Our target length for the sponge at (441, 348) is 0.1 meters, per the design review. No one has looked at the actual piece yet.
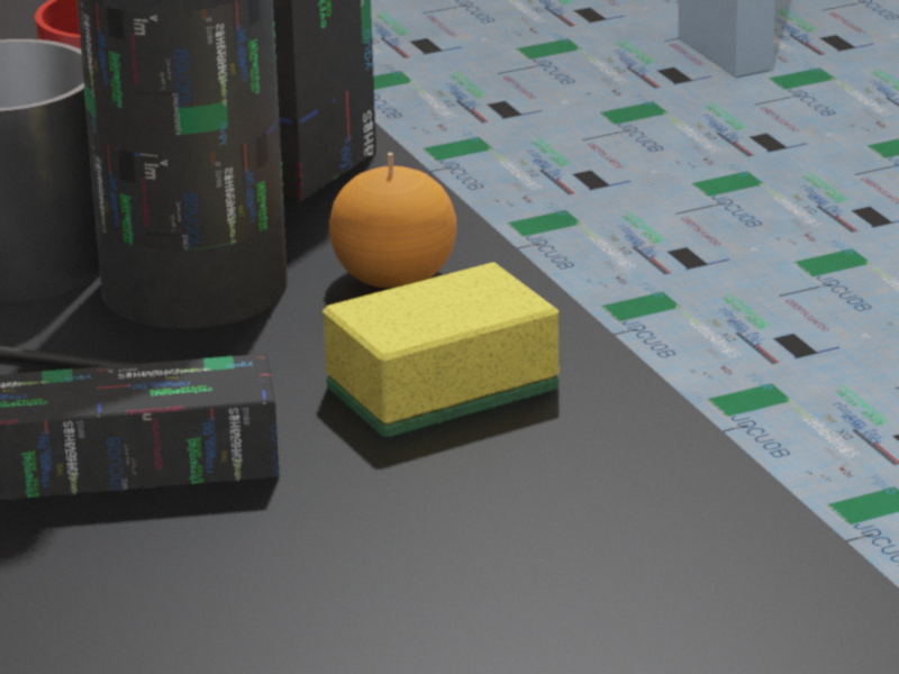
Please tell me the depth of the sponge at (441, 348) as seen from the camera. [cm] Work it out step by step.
Physical span ≈ 10.5 cm
Edges: (327, 379), (558, 319)
Apparent span = √((558 - 327)² + (379 - 319)²) = 239 px
Focal length ≈ 3100 px
Distance from the camera = focal length × physical span / apparent span = 3100 × 10.5 / 239 = 136.2 cm
